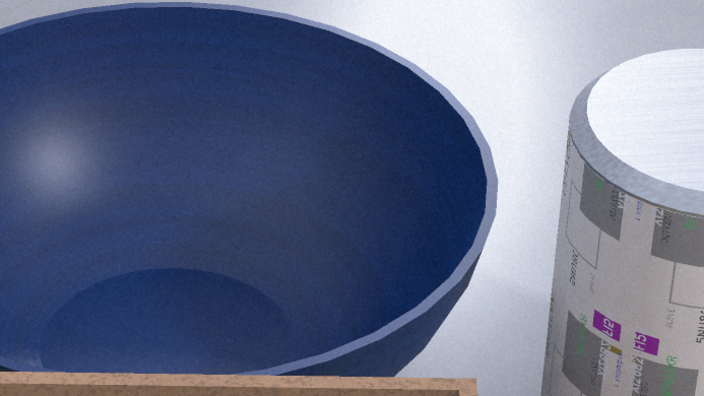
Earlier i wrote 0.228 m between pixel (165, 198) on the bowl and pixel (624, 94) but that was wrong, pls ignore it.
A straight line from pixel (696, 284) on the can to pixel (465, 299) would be 0.14 m long.
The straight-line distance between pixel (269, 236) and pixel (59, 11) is 0.167 m.
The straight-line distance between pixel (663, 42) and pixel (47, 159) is 0.24 m.
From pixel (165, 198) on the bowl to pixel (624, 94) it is 0.177 m.
